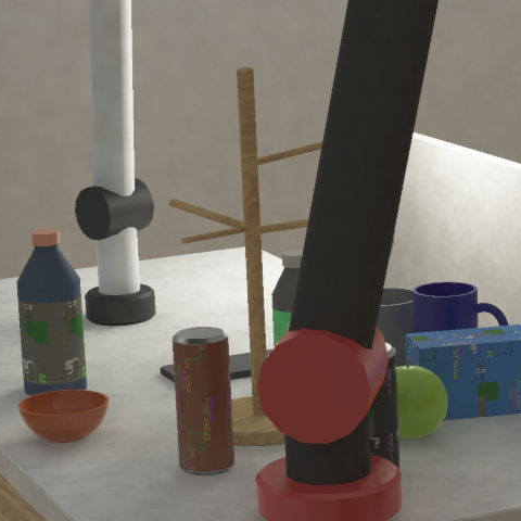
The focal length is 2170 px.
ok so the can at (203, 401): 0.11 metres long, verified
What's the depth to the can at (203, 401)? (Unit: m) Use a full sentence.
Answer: Seen from the camera, the can at (203, 401) lies at a depth of 1.61 metres.
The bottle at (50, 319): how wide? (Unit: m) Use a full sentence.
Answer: In reality, the bottle at (50, 319) is 0.05 metres wide.
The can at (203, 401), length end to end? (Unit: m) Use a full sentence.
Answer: The span of the can at (203, 401) along its longest direction is 0.11 metres.
